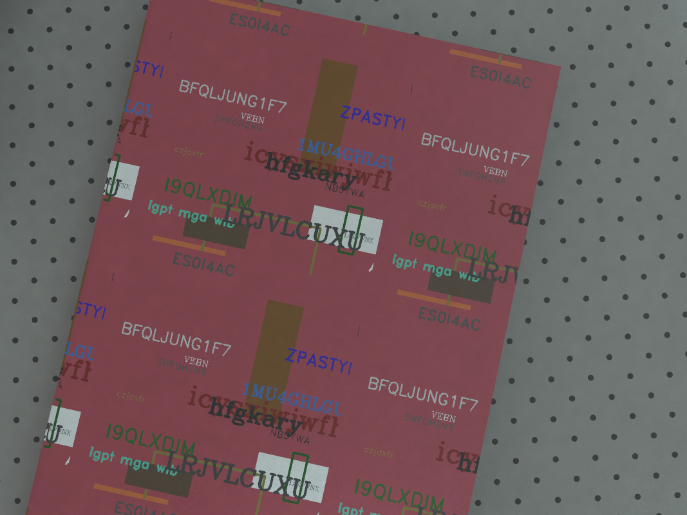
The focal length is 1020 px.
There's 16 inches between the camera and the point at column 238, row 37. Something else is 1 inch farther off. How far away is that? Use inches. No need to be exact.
17
